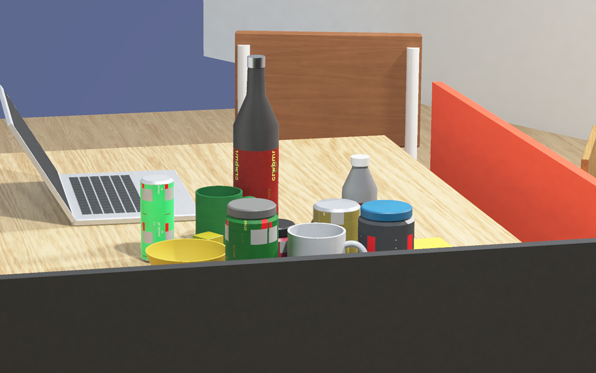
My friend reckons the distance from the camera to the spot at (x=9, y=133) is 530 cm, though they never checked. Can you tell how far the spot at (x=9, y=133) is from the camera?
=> About 724 cm.
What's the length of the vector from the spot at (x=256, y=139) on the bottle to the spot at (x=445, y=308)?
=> Around 74 cm, point to point.
